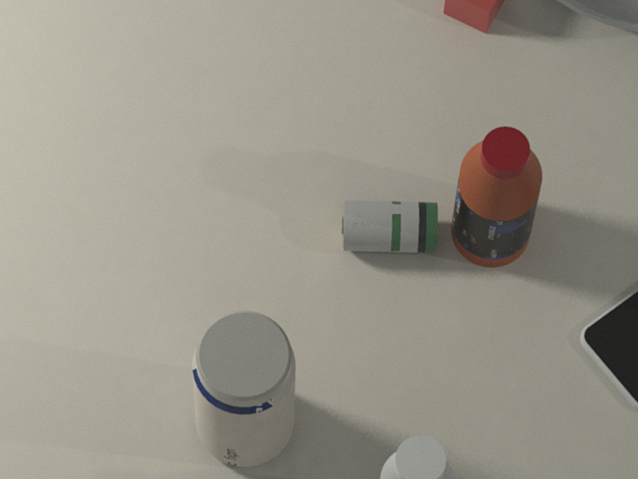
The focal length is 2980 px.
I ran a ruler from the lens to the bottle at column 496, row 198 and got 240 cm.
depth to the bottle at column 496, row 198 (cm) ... 240
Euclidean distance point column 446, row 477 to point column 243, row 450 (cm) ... 19
